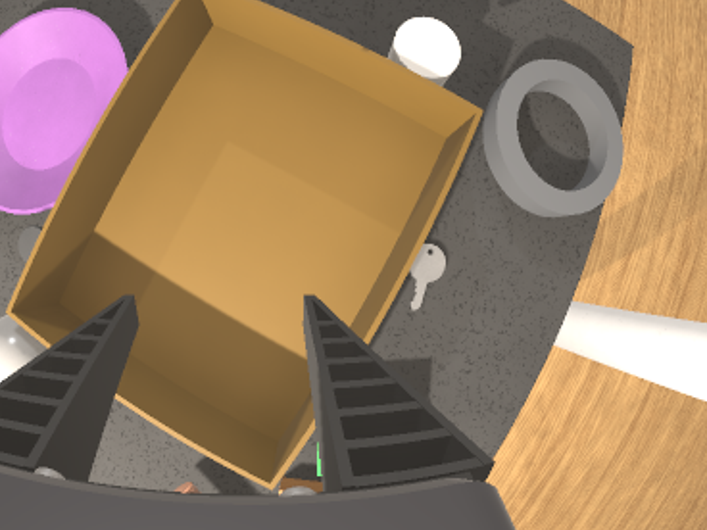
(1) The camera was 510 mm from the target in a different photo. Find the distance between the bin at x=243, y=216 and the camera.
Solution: ~266 mm
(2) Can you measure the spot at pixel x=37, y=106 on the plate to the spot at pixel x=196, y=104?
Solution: ~131 mm
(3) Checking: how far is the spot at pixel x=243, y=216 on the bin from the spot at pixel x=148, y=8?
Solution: ~175 mm
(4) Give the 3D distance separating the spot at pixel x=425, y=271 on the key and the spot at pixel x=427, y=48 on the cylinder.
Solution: ~135 mm
